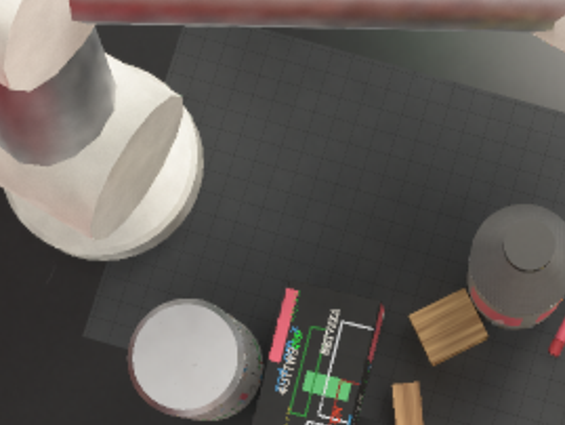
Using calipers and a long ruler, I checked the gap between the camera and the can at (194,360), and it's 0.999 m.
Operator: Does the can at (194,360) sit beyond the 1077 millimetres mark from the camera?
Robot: no
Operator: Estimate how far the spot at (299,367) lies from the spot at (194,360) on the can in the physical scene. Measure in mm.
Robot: It comes to 72 millimetres.
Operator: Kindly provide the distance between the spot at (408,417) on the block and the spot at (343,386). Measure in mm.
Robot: It comes to 69 millimetres.
